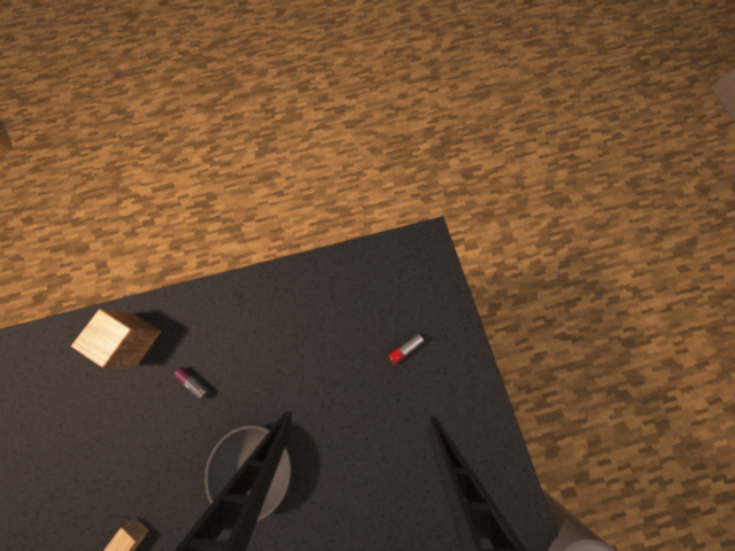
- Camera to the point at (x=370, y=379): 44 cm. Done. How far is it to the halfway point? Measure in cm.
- 22 centimetres.
